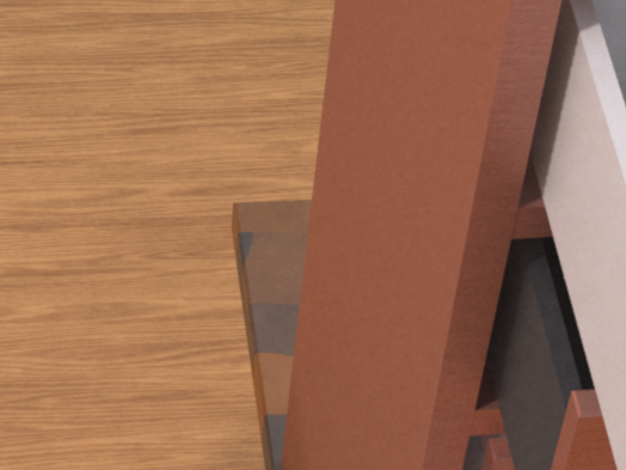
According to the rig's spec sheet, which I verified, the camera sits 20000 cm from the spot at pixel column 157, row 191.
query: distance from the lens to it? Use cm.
That 20000 cm doesn't fit this picture. I'd estimate 278 cm.

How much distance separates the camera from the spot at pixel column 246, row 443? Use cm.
256 cm

